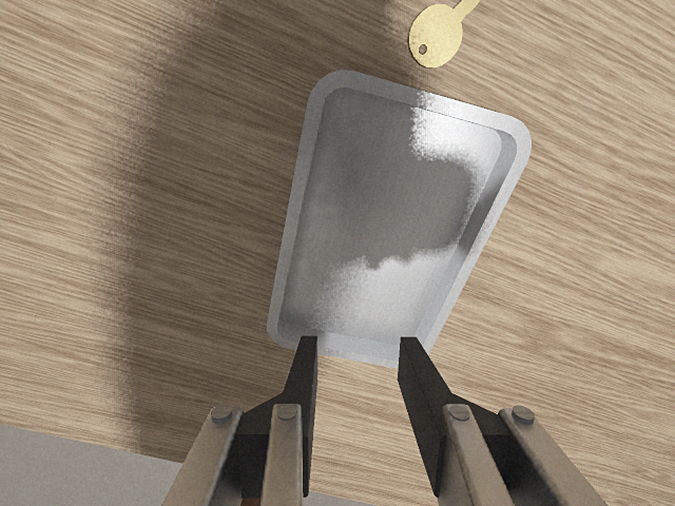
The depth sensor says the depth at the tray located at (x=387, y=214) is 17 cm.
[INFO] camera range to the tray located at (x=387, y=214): 17 cm
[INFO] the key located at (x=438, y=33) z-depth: 13.2 cm
